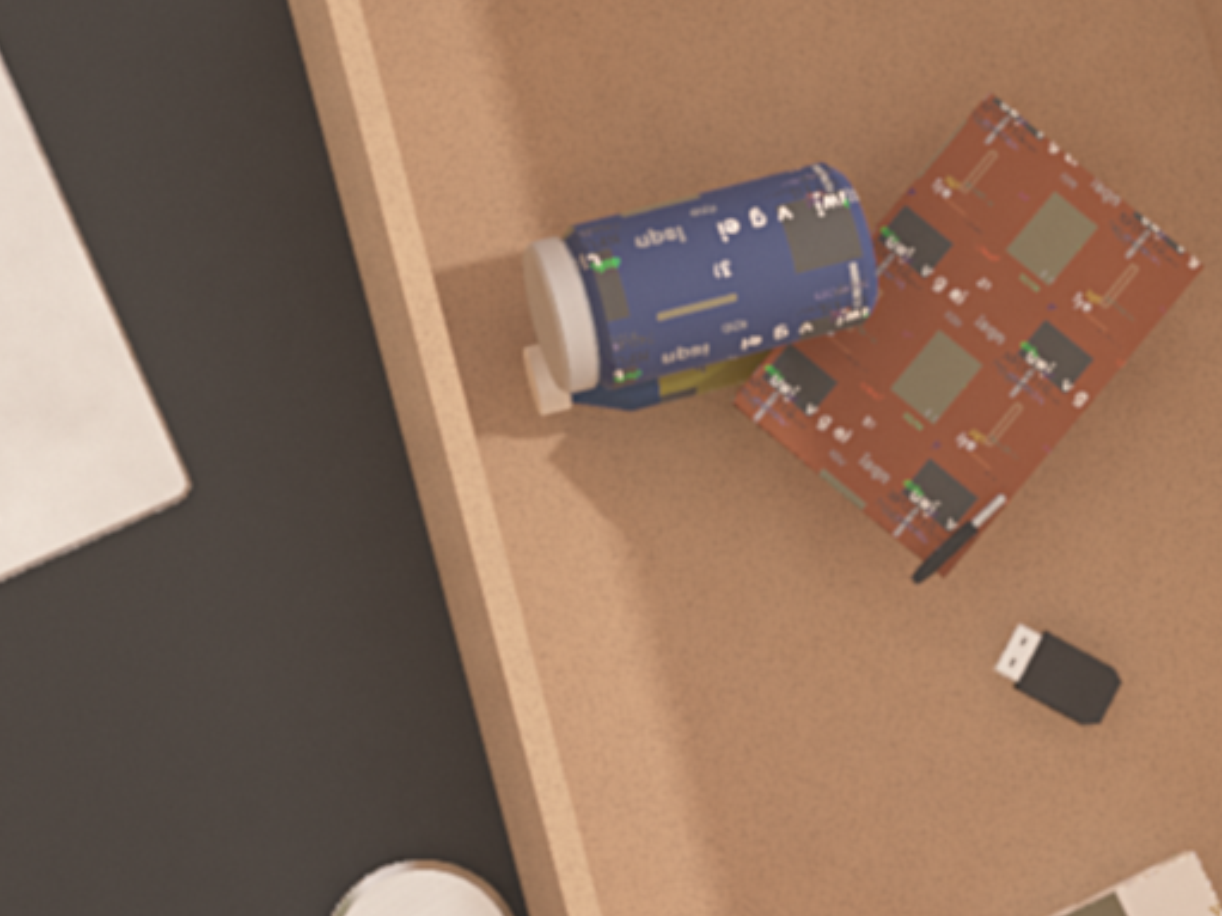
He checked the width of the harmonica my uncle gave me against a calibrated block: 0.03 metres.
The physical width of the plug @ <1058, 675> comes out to 0.03 metres.
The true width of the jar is 0.07 metres.
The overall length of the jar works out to 0.14 metres.
